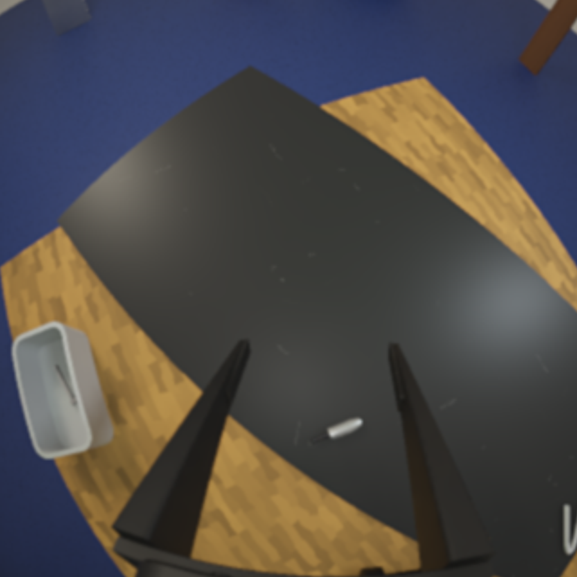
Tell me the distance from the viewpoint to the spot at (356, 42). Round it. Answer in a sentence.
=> Relative to the camera, the spot at (356, 42) sits at a depth of 1.56 m.
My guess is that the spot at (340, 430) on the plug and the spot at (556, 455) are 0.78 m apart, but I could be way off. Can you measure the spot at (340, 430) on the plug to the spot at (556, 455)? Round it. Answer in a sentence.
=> Measured point to point, the spot at (340, 430) on the plug and the spot at (556, 455) are 0.23 m apart.
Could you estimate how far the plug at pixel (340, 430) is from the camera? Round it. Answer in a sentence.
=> Relative to the camera, the plug at pixel (340, 430) sits at a depth of 0.23 m.
